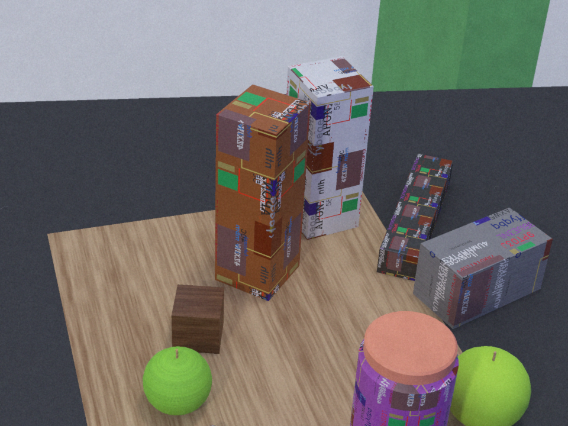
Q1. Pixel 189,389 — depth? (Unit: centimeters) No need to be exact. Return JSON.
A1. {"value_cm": 99}

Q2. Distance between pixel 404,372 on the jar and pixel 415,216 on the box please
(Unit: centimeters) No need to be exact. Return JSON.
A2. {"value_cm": 39}

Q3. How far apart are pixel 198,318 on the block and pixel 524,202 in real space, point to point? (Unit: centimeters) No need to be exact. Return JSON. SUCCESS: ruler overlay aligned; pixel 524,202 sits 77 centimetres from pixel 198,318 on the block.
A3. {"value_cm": 77}

